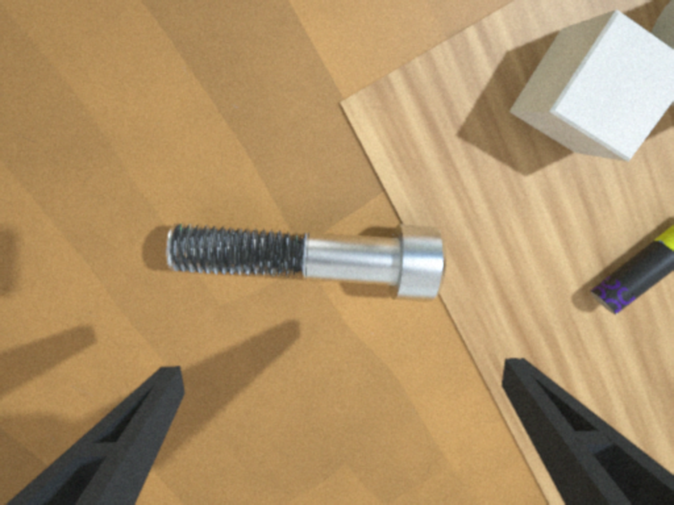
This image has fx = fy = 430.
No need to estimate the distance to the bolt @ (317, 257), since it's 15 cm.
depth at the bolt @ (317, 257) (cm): 15
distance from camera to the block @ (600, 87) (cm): 13
